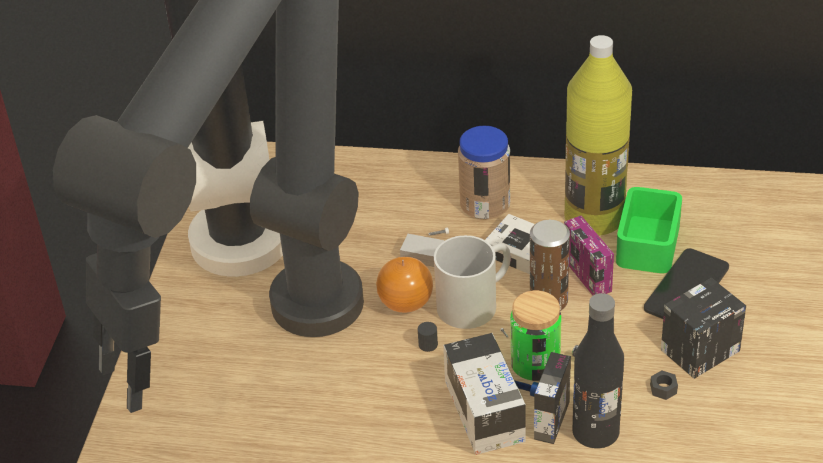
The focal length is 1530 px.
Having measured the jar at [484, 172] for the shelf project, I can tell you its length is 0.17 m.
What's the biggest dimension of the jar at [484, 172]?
0.17 m
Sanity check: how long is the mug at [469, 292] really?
0.16 m
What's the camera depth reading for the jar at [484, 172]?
2.7 m
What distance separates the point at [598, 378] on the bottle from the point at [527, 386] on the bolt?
0.21 m
